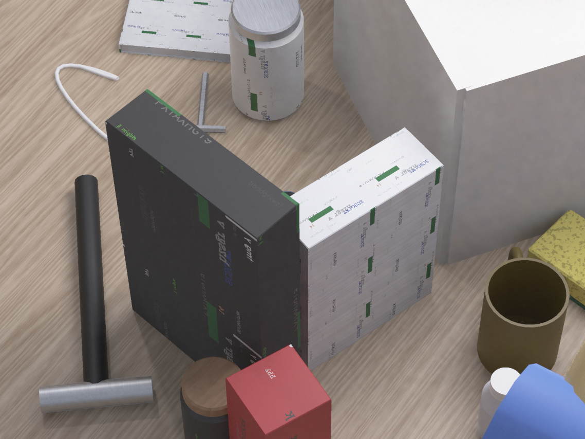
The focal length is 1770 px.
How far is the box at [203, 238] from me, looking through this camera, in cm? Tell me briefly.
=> It's 157 cm away.
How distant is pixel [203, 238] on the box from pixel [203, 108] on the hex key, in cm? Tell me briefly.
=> They're about 42 cm apart.
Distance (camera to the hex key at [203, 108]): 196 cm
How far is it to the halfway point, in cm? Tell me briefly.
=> It works out to 98 cm.
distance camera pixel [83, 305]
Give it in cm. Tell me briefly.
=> The camera is 179 cm from pixel [83, 305].
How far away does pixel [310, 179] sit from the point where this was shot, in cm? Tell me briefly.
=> It's 191 cm away.
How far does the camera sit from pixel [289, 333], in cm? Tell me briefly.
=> 166 cm.
